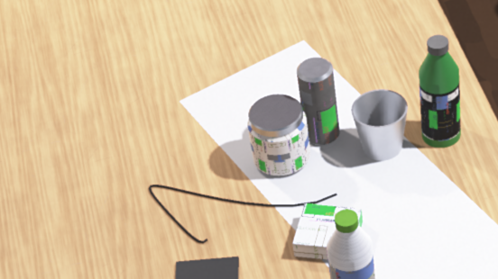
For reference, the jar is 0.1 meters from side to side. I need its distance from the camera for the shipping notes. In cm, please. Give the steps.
Physical size = 10.0 cm (your figure)
Edges: (250, 139), (307, 129)
Apparent size = √((307 - 250)² + (139 - 129)²) = 58 px
Focal length ≈ 1470 px
Distance = focal length · physical size / apparent size = 1470 · 10.0 / 58 = 253.4 cm
